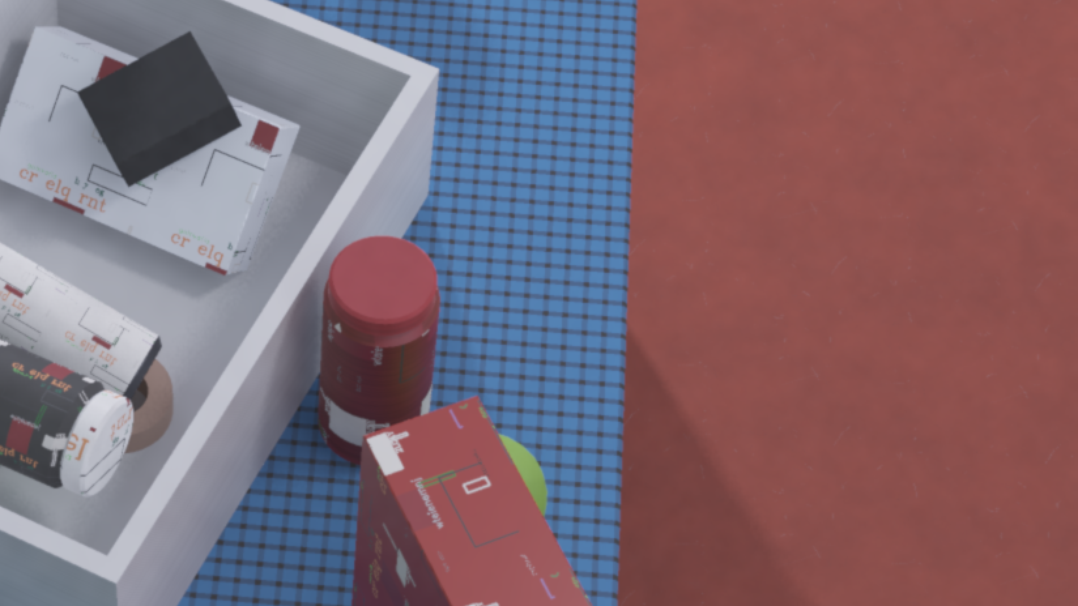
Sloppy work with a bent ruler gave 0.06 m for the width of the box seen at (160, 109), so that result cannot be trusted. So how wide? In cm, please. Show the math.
Depth ≈ 174.0 cm
Opposite edges: (103, 139), (216, 78)
Span in pixels = √((216 − 103)² + (139 − 78)²) = 128 px
Focal length ≈ 3050 px
Actual span = depth × span in pixels ÷ focal length = 174.0 × 128 ÷ 3050 = 7.3 cm
